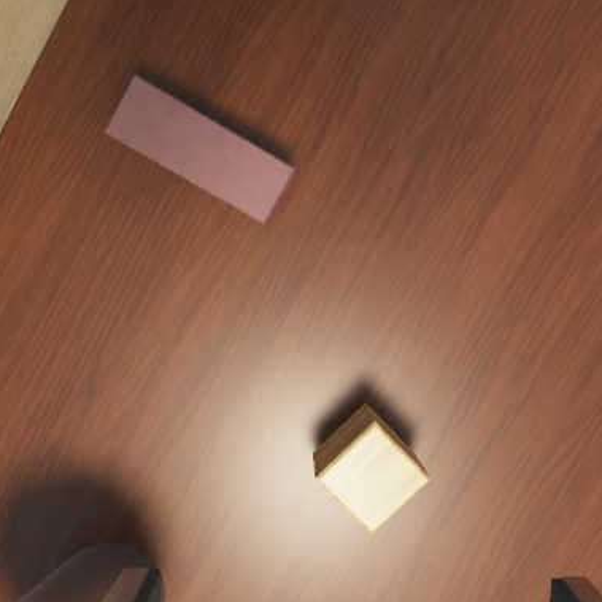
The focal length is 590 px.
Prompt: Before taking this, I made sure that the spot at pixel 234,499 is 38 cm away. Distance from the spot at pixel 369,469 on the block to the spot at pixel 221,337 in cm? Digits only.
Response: 12.1

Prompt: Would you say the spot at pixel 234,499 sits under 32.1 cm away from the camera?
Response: no

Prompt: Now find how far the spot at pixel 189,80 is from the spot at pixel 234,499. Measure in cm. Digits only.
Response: 26.3

